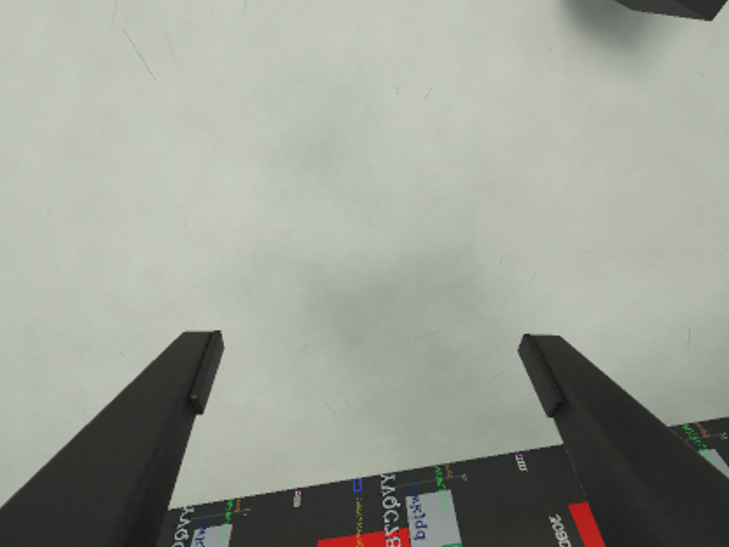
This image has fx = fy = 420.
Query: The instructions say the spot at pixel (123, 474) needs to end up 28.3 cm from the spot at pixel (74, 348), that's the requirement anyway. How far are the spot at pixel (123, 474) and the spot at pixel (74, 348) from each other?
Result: Roughly 30.9 cm
